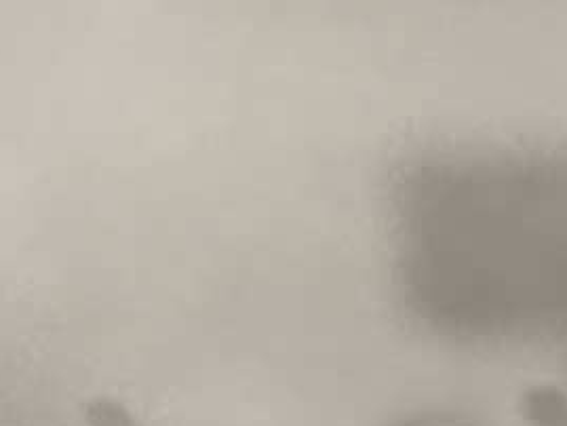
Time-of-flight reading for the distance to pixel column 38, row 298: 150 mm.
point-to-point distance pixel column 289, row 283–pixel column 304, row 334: 13 mm
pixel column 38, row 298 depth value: 150 mm
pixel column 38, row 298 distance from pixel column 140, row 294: 20 mm
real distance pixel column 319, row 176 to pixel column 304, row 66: 21 mm
